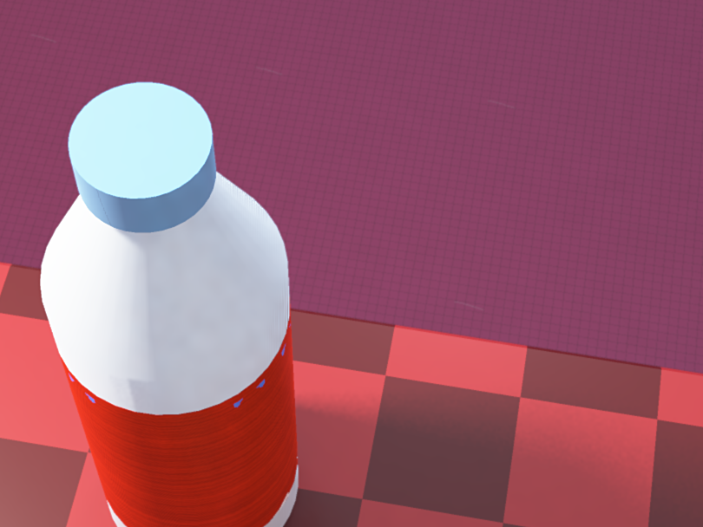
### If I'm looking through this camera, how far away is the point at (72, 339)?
357 mm from the camera.

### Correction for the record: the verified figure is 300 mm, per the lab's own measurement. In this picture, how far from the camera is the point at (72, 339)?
The camera is 300 mm from the point at (72, 339).

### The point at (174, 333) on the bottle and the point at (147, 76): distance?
It comes to 1155 mm.

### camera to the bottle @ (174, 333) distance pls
Depth: 292 mm.

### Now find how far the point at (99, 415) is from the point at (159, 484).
Straight line: 28 mm.

